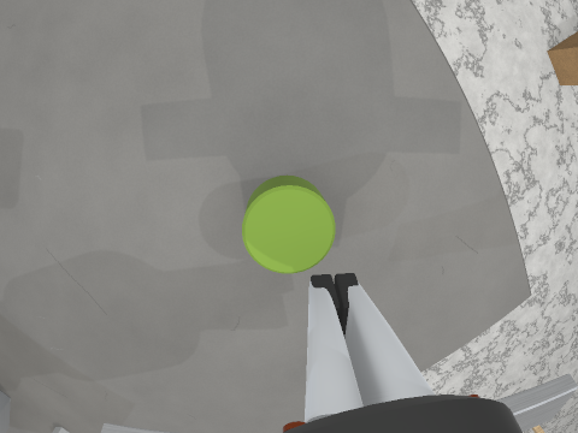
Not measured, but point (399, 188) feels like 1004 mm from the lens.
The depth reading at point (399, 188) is 132 mm.
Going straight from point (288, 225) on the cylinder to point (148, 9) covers 100 mm.
